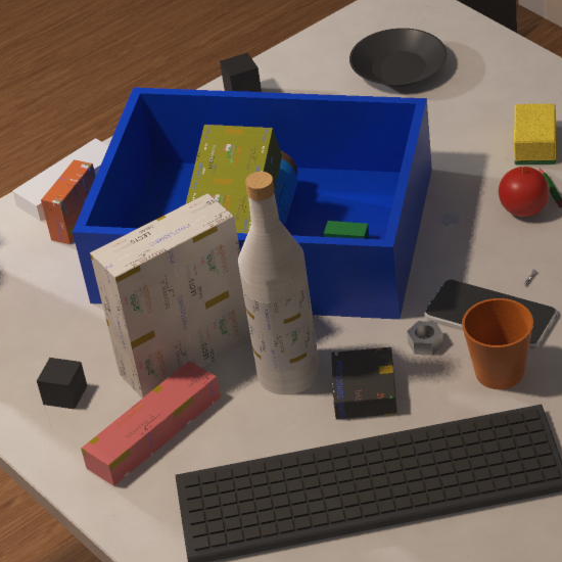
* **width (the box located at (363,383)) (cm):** 7
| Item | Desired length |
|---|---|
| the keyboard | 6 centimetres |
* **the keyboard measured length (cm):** 43
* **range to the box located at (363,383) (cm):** 220
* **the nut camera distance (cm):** 229
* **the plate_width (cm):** 14
